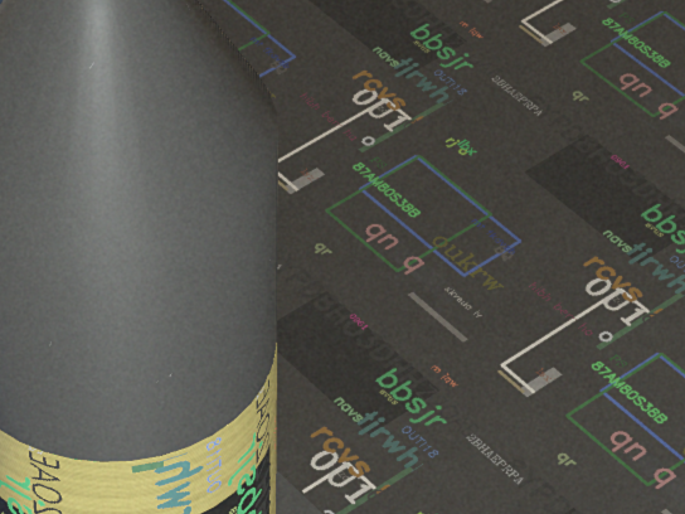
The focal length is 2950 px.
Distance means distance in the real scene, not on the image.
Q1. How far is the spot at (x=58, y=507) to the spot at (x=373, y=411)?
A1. about 1.347m

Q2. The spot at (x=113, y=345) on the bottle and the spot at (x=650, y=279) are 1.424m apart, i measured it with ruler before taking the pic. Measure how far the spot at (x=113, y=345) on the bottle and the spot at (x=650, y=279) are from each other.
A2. 1.424m

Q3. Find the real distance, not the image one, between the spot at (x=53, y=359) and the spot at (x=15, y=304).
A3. about 0.018m

